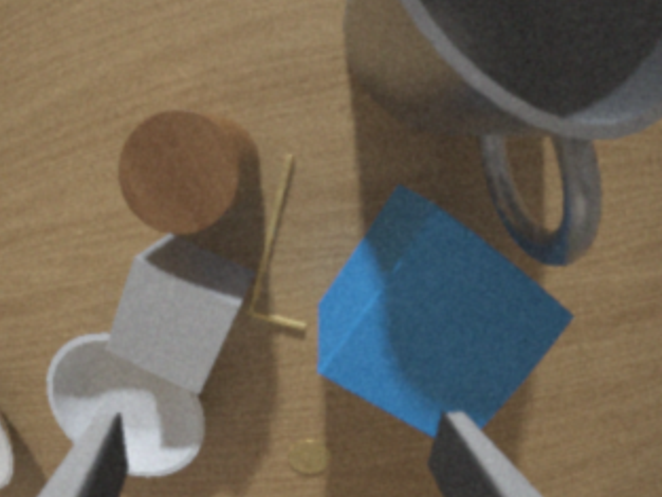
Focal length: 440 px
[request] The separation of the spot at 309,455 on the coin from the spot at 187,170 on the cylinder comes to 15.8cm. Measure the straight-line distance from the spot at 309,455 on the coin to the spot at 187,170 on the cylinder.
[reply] 15.8cm.
